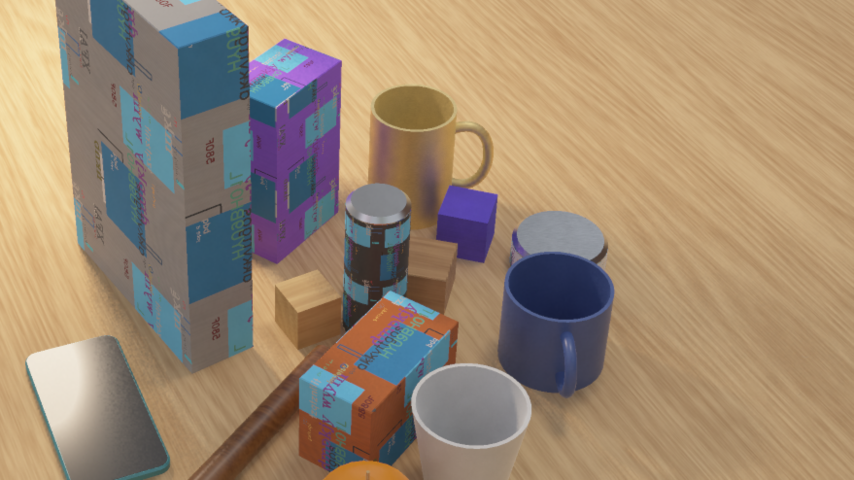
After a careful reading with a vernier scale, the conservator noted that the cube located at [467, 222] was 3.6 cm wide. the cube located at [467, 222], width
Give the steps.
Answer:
True size = 3.6 cm (as stated)
No estimate is needed, so the answer is 3.6 cm.
